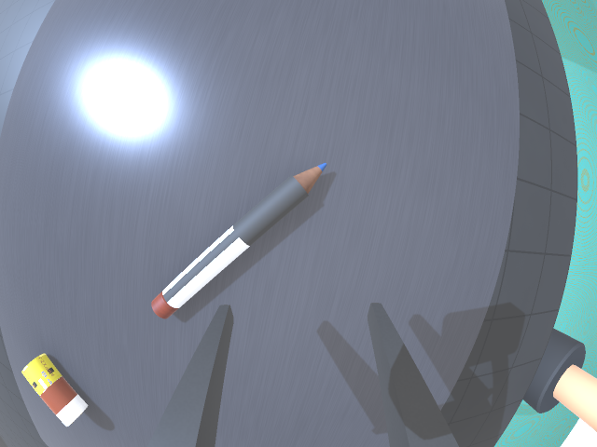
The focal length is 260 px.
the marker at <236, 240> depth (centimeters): 12
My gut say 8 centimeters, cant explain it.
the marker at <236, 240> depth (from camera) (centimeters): 12
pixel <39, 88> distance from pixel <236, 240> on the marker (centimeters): 22
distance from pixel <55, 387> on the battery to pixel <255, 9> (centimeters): 32
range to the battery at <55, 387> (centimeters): 12
